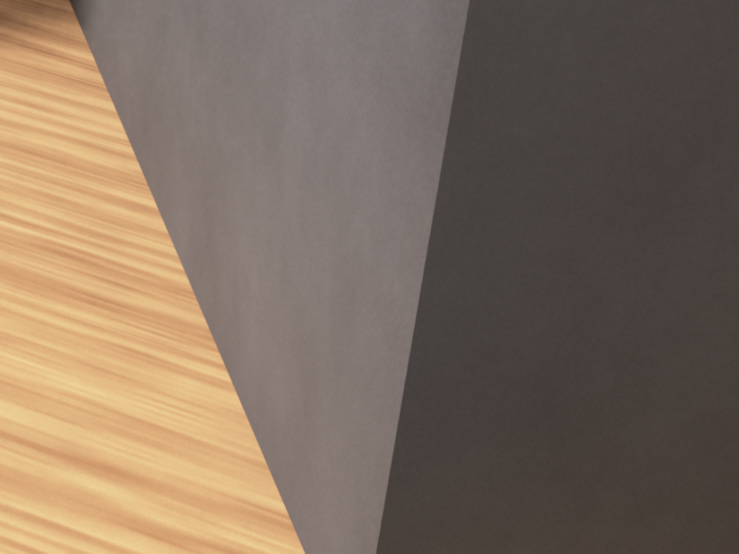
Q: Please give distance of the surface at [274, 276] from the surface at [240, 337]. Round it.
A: My estimate is 0.04 m.
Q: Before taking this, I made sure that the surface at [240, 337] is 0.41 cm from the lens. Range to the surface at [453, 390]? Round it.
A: 0.3 m, roughly.
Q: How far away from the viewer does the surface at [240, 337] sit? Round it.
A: It looks closer to 0.41 m, so I'd double-check that 0.41 cm.
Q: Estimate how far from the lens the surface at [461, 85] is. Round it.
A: Approximately 0.27 m.
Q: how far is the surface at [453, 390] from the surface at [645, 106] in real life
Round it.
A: Just about 0.06 m.
